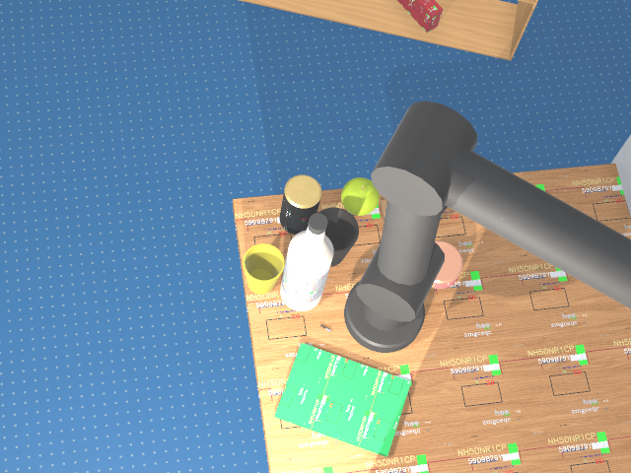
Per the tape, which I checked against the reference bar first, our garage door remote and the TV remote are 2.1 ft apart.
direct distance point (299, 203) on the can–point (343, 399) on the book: 1 ft
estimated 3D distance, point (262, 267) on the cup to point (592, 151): 5 ft
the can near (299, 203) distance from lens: 7 ft
